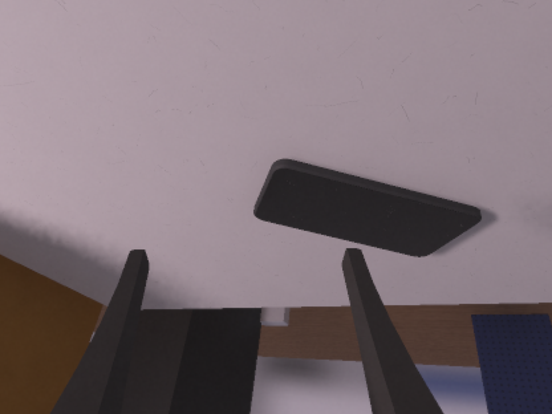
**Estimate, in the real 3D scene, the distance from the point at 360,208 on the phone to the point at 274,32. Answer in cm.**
14

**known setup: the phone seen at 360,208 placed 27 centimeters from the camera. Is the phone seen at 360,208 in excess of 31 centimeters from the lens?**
Nope.

